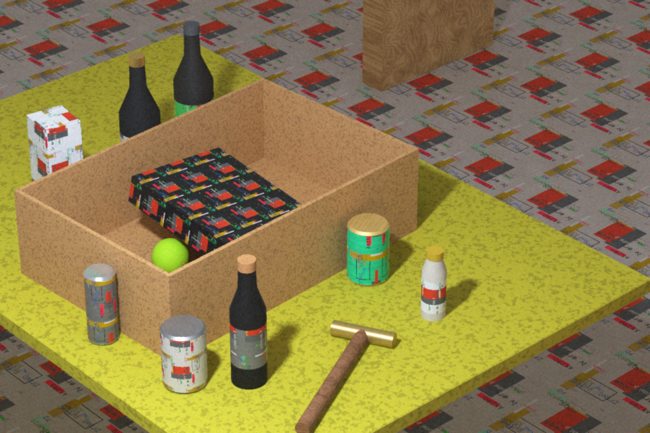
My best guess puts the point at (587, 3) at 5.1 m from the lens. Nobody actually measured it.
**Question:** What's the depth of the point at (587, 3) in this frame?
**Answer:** It's about 6.3 m away.

